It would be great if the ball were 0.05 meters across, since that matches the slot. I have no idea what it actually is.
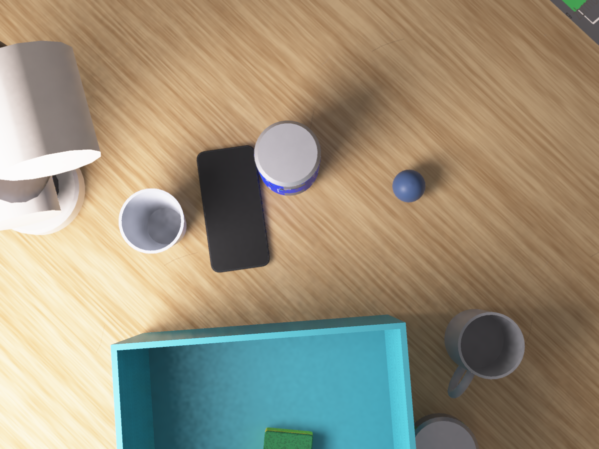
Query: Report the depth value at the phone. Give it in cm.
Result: 99.9 cm
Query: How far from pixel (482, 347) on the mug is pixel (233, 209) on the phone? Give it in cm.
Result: 34.6 cm
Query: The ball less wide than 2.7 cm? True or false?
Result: false
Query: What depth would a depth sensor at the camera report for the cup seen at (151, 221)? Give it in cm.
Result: 100.3 cm
